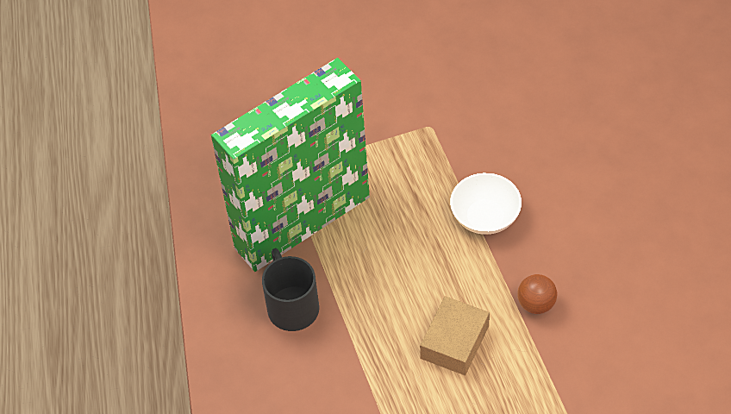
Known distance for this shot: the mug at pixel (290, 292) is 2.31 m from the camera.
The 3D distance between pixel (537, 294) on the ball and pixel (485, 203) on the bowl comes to 0.21 m.
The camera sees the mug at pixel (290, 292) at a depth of 2.31 m.
